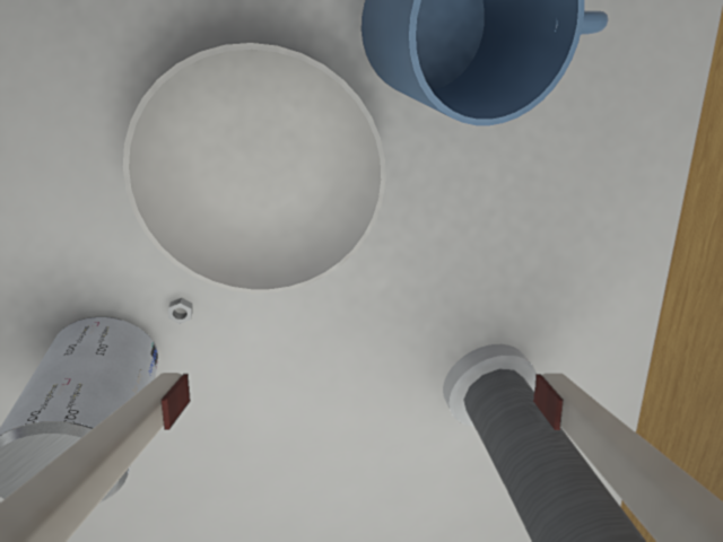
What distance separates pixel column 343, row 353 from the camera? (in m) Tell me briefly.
About 0.402 m from the camera.

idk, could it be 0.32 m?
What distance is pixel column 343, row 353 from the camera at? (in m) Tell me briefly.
Roughly 0.402 m.

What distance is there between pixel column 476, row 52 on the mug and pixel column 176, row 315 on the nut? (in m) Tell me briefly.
Estimated: 0.281 m.

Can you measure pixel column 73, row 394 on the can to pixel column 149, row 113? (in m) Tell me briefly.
Approximately 0.167 m.

